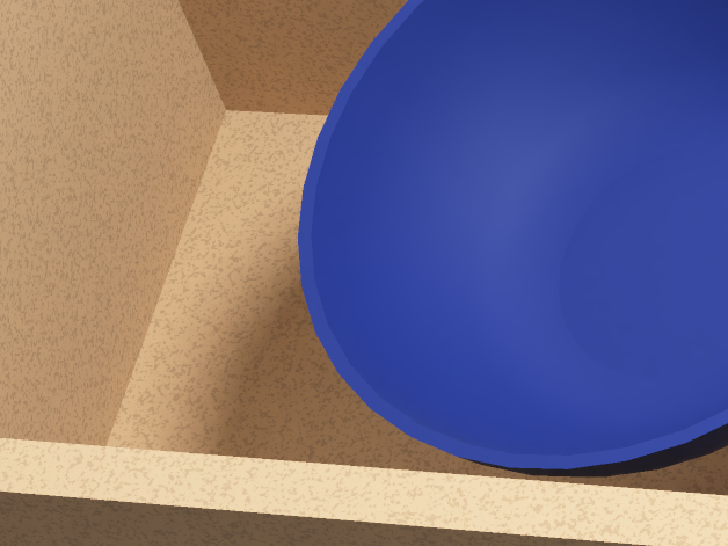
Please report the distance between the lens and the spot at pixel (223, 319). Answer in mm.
roughly 1041 mm
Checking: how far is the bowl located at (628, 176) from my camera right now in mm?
roughly 937 mm
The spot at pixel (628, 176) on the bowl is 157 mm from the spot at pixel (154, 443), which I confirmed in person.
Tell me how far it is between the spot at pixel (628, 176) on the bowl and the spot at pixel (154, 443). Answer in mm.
157 mm
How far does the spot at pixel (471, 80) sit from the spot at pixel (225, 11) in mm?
roughly 130 mm
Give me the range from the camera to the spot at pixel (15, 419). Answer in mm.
roughly 1049 mm
